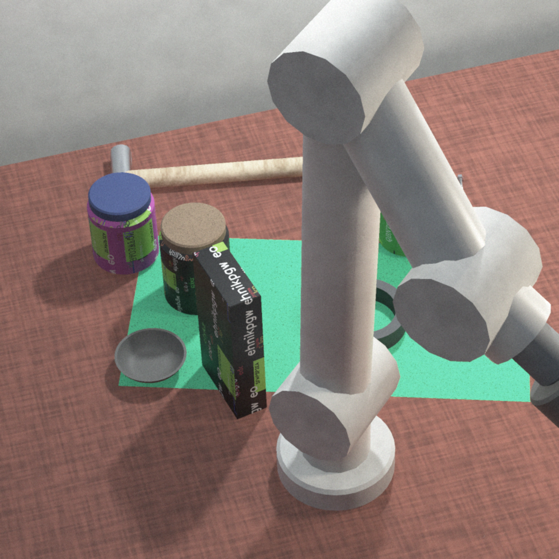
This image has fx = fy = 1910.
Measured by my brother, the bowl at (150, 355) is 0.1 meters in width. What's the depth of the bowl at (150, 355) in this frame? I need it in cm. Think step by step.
Actual size = 10.0 cm (as stated)
Endpoints: (114, 355), (186, 355)
Size in the image = 186 - 114 = 72 px
Distance from the camera = focal length × actual size / size in the image = 1910 × 10.0 / 72 = 265.3 cm
